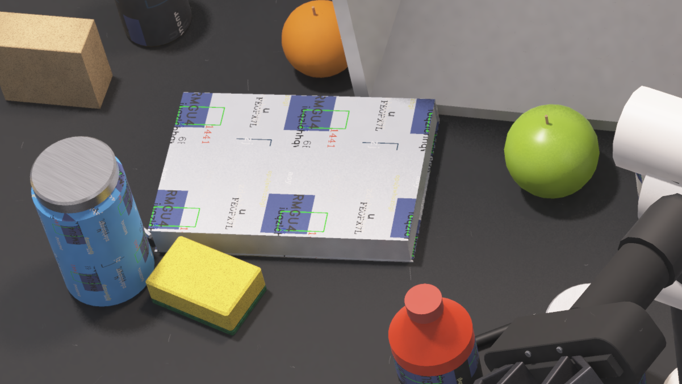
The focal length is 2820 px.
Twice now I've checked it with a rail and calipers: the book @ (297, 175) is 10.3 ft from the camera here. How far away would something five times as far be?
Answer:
51.5 ft
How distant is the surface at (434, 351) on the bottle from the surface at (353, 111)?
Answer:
1.4 ft
